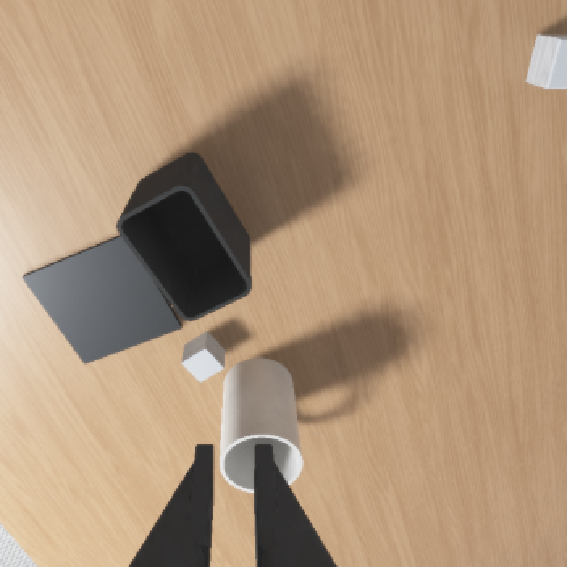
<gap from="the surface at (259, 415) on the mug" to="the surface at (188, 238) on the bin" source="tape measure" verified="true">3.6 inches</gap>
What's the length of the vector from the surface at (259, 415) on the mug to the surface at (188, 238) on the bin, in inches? 3.6 inches, going by the figure you gave.
